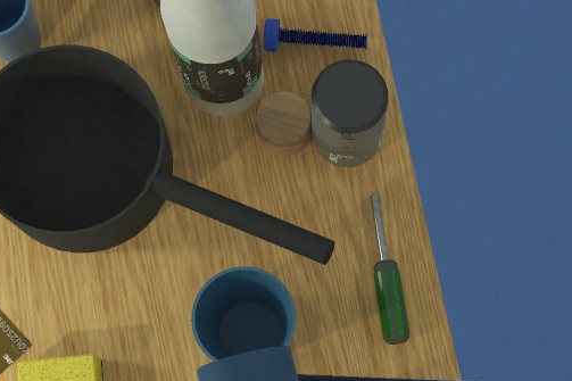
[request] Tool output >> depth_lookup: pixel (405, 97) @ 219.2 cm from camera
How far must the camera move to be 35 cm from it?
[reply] 184.2 cm
